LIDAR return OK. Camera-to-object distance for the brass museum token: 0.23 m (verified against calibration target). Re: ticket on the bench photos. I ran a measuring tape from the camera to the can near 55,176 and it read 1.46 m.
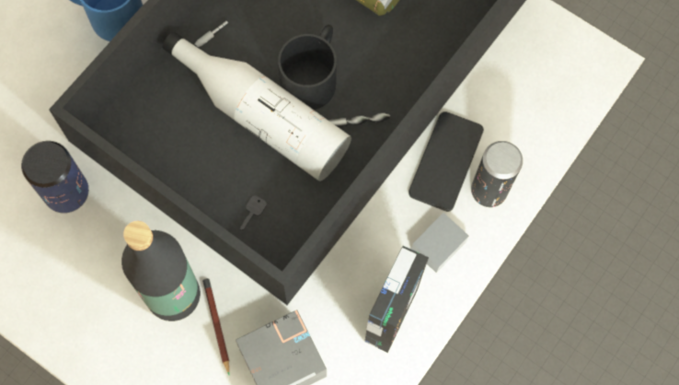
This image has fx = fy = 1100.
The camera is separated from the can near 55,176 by 1.46 m.
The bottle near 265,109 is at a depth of 1.54 m.
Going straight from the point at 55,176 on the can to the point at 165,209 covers 0.16 m.
